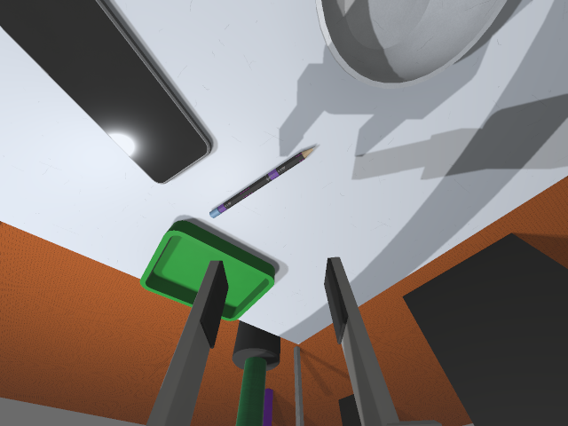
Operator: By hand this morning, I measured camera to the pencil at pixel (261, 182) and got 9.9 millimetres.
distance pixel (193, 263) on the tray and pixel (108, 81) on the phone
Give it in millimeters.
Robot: 203 millimetres
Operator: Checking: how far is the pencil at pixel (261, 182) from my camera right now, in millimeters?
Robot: 9.9 millimetres can't be right. It looks like about 204 millimetres.
